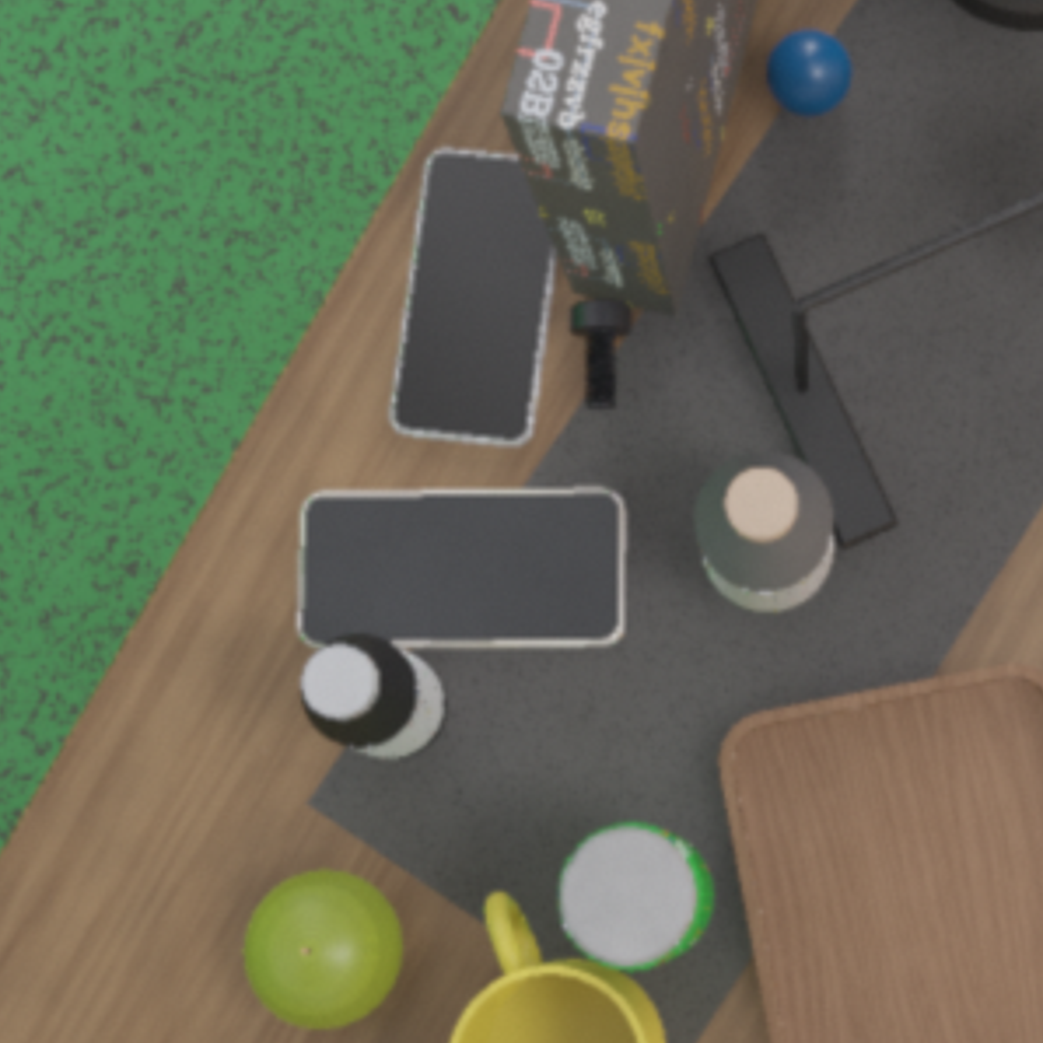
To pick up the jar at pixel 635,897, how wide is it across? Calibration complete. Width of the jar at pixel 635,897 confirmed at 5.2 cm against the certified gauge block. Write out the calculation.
Physical size ≈ 5.2 cm (your figure)
There's nothing to calculate: the width is 5.2 cm.
